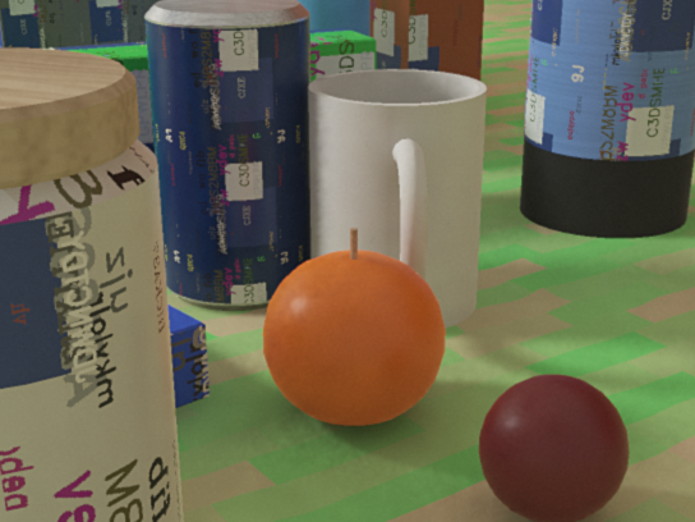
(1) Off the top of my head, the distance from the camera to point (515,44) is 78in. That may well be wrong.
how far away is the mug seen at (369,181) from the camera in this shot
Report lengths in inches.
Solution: 16.6
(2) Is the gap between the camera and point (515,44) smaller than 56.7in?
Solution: Yes
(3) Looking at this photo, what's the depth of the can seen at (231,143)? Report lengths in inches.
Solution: 17.1
